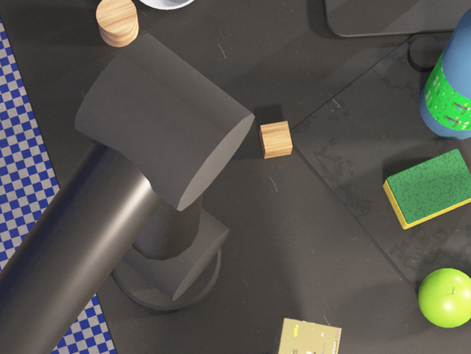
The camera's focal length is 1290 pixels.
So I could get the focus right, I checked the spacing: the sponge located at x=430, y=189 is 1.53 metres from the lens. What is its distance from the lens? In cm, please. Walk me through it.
Depth = 153.0 cm, as given
So the depth is 153.0 cm.
